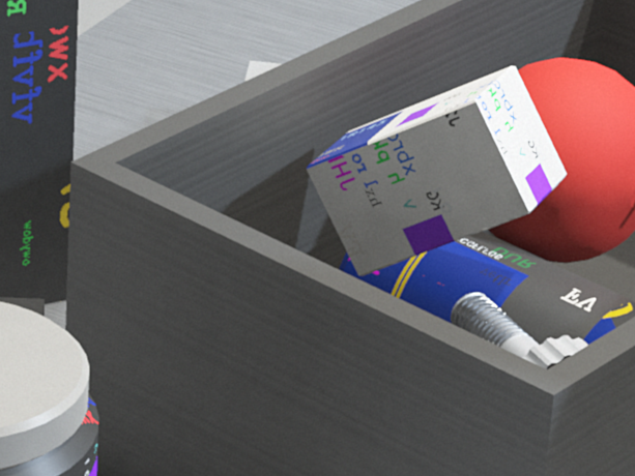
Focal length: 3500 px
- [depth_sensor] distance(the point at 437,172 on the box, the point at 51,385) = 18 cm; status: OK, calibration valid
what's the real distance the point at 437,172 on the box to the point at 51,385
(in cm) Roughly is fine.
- 18 cm
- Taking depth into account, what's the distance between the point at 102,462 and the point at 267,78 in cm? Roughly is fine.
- 14 cm
